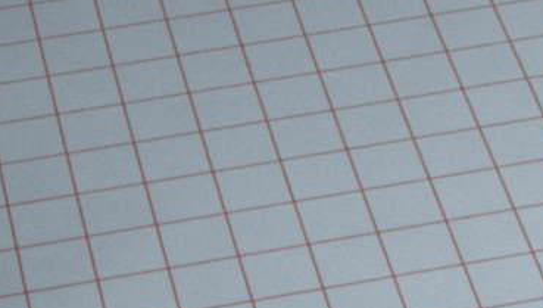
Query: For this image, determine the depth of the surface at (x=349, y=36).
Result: Somewhere near 1.98 m.
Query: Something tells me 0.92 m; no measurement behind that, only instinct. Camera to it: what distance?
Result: Estimated at 1.98 m.
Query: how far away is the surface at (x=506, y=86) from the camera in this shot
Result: Around 1.92 m.
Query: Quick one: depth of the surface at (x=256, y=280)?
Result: Roughly 1.78 m.
